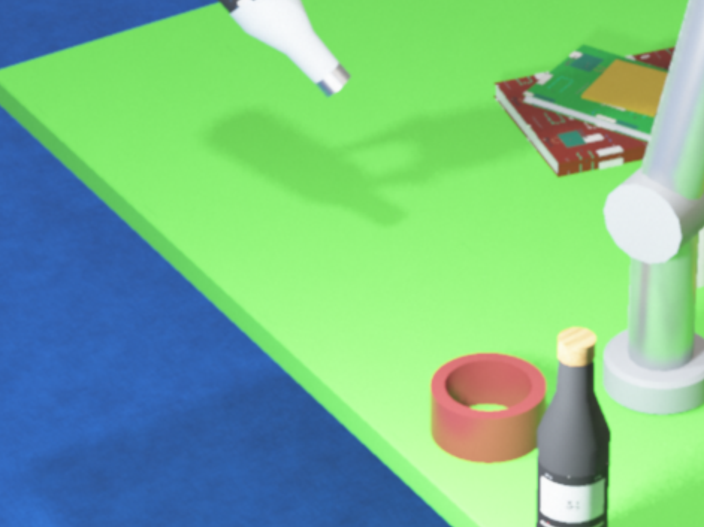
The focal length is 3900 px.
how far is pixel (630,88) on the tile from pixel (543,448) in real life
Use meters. ~0.8 metres
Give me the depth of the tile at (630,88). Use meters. ~3.8 metres
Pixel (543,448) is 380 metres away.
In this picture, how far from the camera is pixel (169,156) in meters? ~3.8 metres
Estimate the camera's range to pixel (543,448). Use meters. 380 metres can't be right. It looks like about 3.2 metres.
